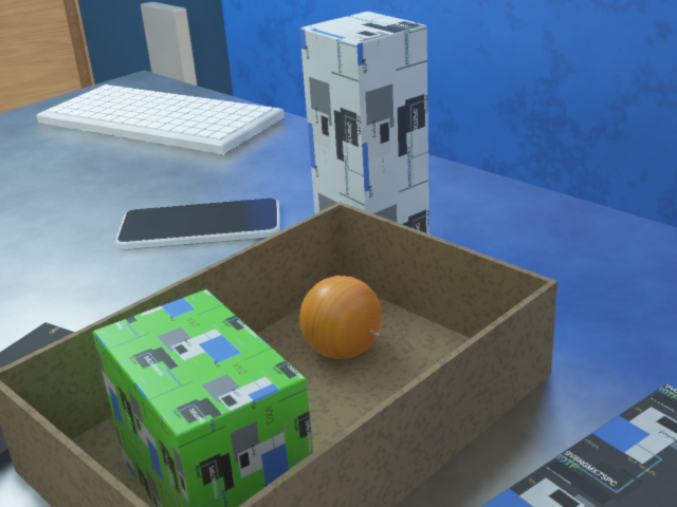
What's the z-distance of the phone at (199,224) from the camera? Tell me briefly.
The camera sees the phone at (199,224) at a depth of 82.2 cm.
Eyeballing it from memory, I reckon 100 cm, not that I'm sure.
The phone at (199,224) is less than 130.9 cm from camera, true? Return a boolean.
true
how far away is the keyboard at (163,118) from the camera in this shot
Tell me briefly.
Seen from the camera, the keyboard at (163,118) lies at a depth of 106.8 cm.
